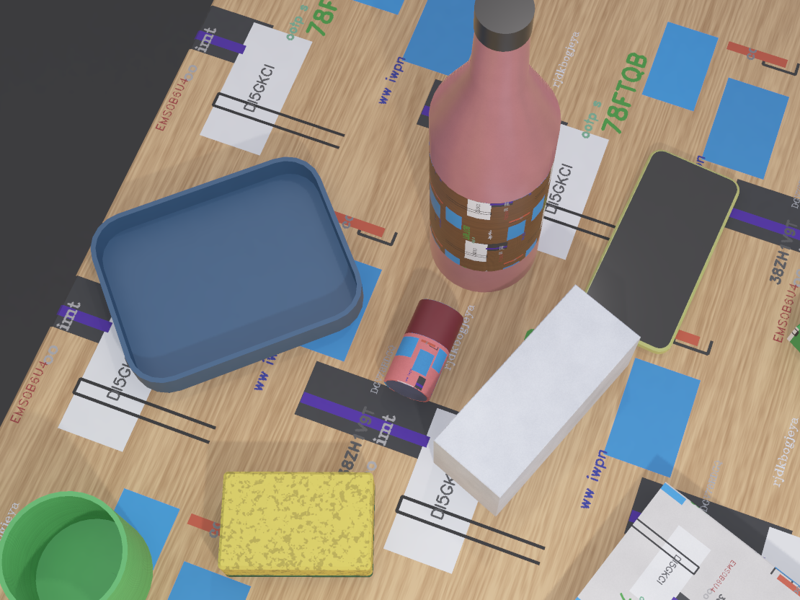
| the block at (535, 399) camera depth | 83.9 cm |
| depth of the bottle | 74.1 cm |
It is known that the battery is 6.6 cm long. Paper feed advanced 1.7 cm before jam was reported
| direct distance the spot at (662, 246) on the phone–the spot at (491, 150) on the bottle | 23.5 cm |
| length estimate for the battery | 6.6 cm |
